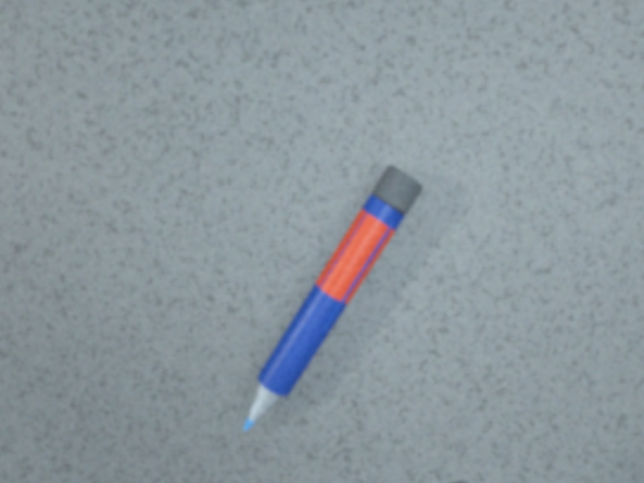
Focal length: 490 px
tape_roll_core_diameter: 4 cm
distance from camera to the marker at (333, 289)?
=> 19.6 cm
